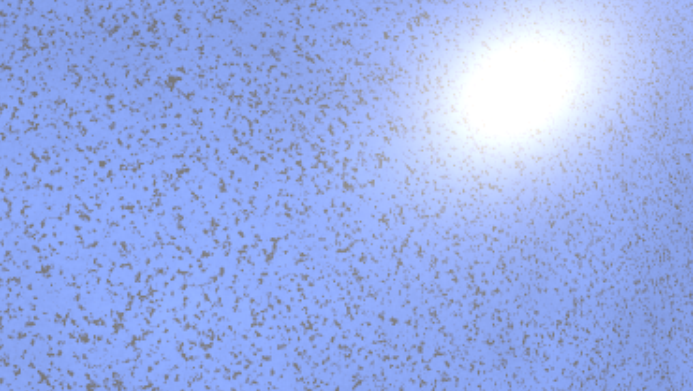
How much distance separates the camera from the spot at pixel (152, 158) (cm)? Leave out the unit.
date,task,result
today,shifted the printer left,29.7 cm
12.7
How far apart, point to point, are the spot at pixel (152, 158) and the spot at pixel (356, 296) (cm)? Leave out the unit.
5.1
